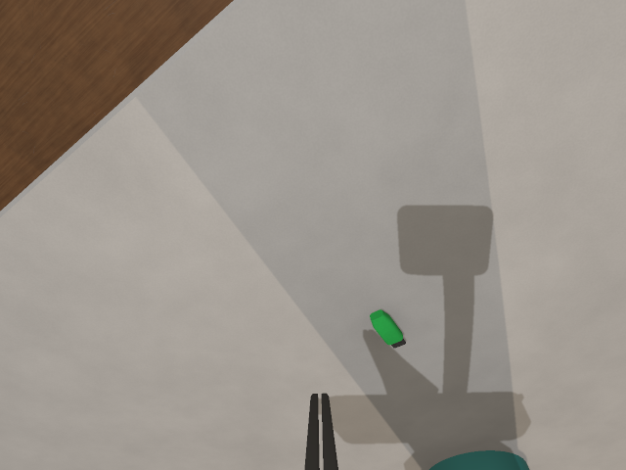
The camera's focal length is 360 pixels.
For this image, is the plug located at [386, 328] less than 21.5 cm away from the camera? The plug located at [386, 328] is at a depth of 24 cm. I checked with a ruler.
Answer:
no
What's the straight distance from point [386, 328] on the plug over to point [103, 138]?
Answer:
~19.9 cm
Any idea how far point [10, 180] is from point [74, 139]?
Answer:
~36 cm
